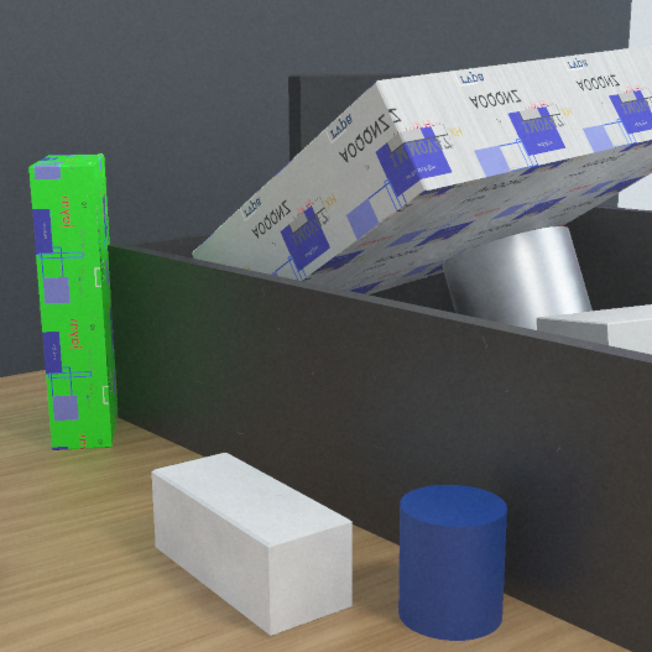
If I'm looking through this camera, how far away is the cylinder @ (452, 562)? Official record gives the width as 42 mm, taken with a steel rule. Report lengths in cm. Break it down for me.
Actual size = 4.2 cm (given)
Opposite edges: (400, 562), (504, 563)
Size in the image = sqrt((504 - 400)^2 + (563 - 562)^2) = 104 px
Focal length ≈ 1030 px
Distance = focal length * actual size / size in the image = 1030 * 4.2 / 104 = 41.6 cm
